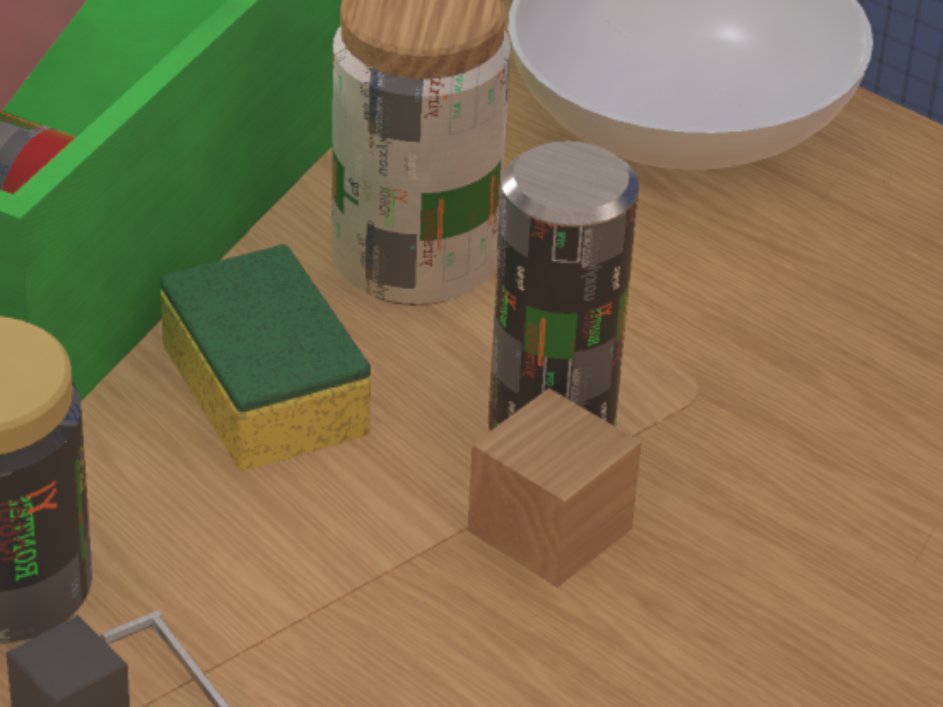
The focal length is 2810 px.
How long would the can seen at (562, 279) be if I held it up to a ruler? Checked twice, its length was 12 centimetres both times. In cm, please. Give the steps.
True size ≈ 12.0 cm (from the question)
There's nothing to calculate: the length is 12.0 cm.
